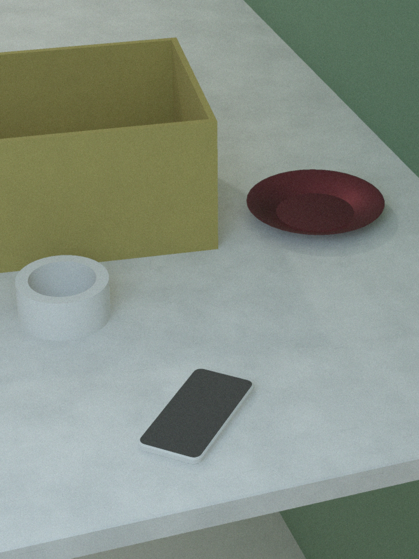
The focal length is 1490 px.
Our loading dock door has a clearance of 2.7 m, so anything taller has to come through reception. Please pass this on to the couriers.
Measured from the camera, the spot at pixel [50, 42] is 2.36 m away.
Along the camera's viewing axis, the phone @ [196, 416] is 1.5 m out.
